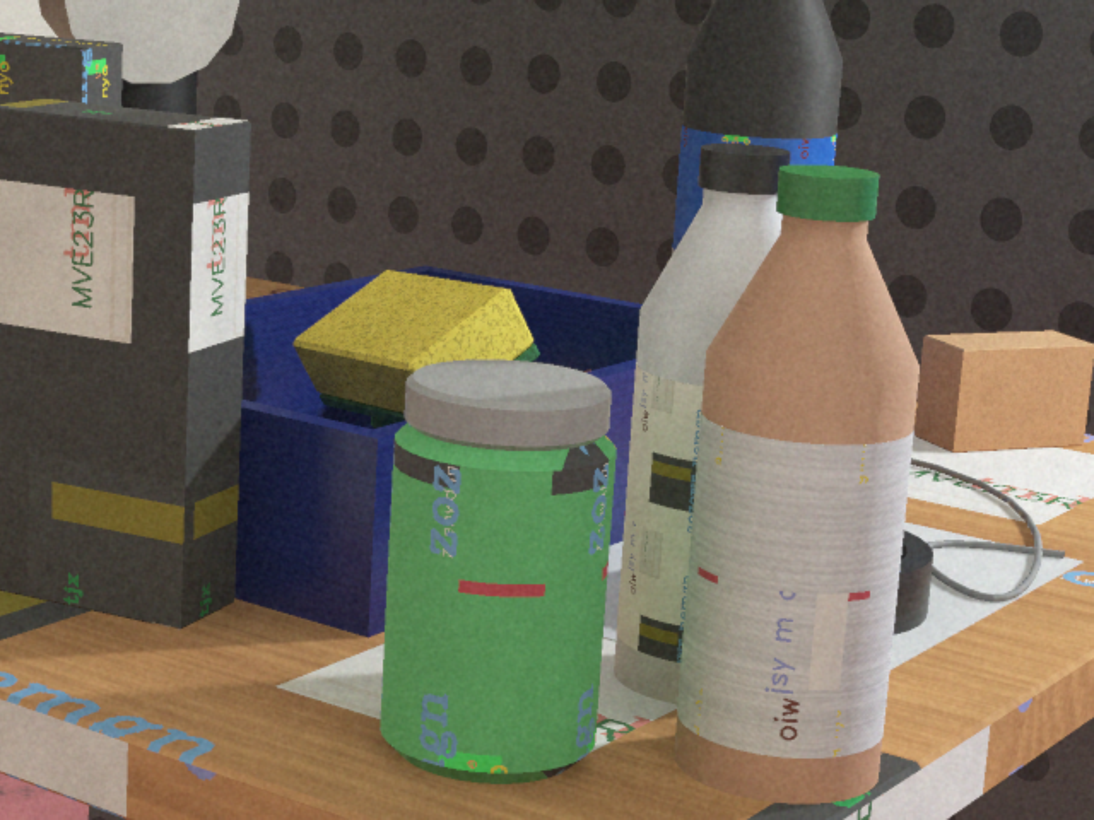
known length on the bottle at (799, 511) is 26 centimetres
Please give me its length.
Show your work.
Physical span ≈ 26.0 cm (from the question)
Answer: 26.0 cm
